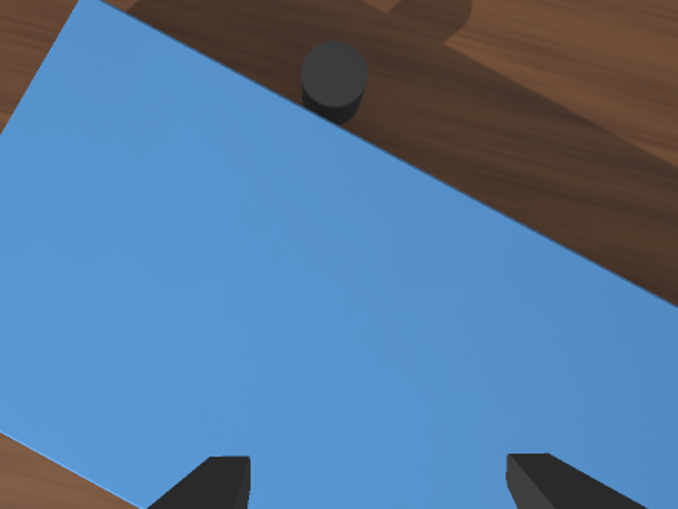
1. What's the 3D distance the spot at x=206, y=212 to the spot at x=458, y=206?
0.069 m.
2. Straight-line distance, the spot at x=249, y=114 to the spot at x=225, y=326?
0.058 m.
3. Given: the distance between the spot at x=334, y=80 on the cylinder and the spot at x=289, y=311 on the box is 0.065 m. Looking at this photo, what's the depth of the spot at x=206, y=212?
0.155 m.
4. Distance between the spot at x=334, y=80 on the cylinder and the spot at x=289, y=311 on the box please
0.065 m.
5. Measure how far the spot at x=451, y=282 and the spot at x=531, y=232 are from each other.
0.026 m.
